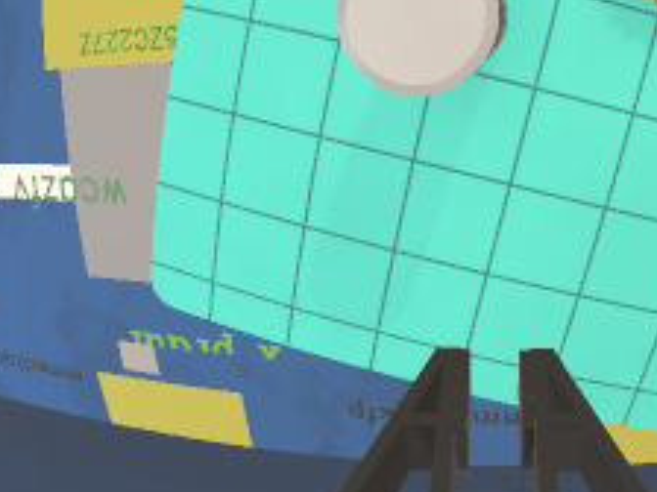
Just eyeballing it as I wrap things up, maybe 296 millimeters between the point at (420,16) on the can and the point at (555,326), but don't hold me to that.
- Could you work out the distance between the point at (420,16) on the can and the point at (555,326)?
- 225 millimeters
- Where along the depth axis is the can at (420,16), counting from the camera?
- 192 millimeters
